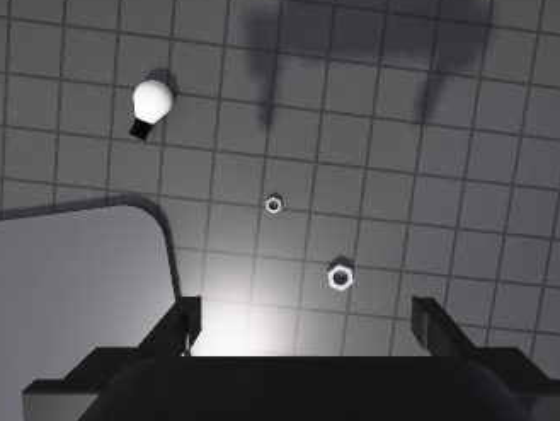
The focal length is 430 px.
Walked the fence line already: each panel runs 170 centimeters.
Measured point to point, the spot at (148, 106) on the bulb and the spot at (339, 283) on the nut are 17 centimeters apart.
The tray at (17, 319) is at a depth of 30 centimeters.
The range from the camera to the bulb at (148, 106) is 26 centimeters.
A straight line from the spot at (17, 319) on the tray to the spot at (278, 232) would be 19 centimeters long.
